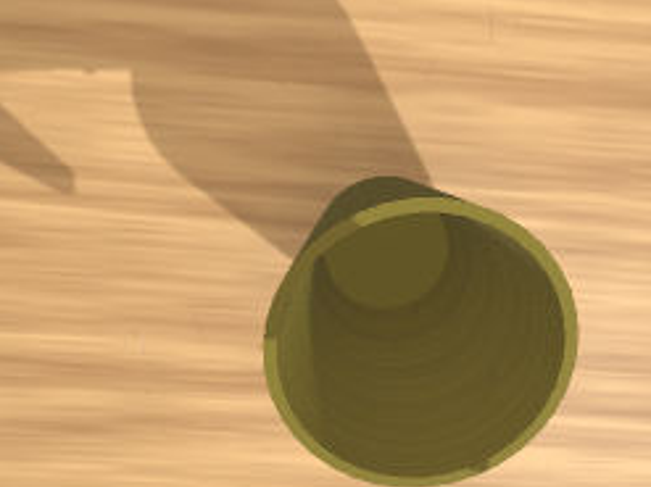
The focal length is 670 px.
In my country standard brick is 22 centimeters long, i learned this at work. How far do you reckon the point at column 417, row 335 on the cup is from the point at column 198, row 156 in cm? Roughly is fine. 9 centimeters.
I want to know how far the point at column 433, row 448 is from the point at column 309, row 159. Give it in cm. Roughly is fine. 11 centimeters.
